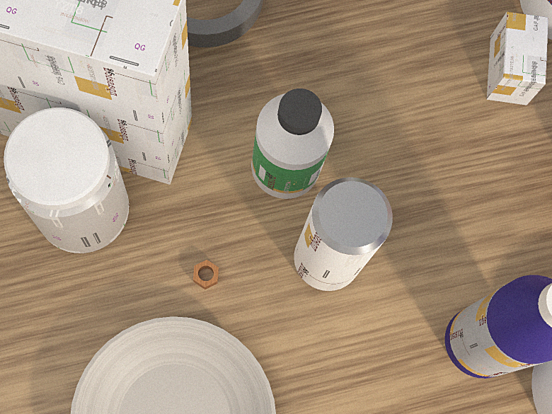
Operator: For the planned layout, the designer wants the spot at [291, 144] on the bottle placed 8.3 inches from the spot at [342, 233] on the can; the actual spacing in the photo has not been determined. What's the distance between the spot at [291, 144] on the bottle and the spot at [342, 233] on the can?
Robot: About 3.4 inches apart.
